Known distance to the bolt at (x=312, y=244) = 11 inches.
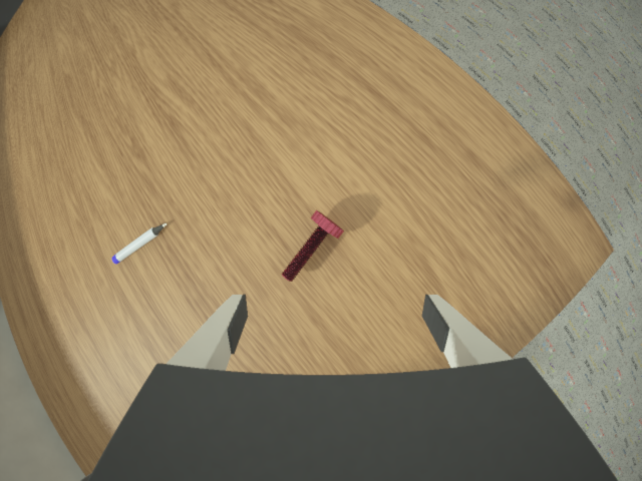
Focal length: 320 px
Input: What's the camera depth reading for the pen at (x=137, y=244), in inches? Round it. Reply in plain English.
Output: That's 13 inches.
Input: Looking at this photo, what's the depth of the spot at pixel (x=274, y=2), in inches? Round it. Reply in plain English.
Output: It's 13 inches away.
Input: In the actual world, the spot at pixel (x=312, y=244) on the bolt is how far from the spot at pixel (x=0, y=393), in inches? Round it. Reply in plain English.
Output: 30 inches
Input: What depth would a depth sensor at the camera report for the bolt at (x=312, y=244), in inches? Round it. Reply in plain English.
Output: Depth: 11 inches.
